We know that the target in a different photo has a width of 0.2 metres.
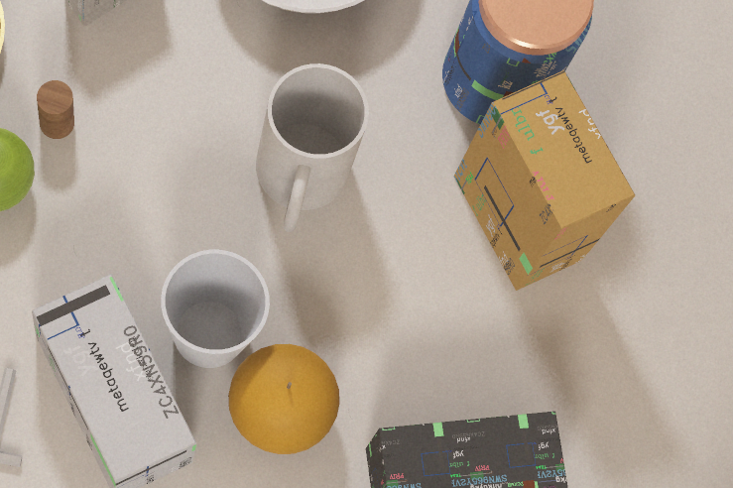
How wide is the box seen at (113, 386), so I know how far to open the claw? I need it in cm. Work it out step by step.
Distance from the camera ≈ 130.8 cm
Edges: (71, 406), (155, 365)
Size in the image = √((155 - 71)² + (406 - 365)²) = 93 px
Focal length ≈ 1830 px
True size = distance from the camera · size in the image / focal length = 130.8 · 93 / 1830 = 6.6 cm
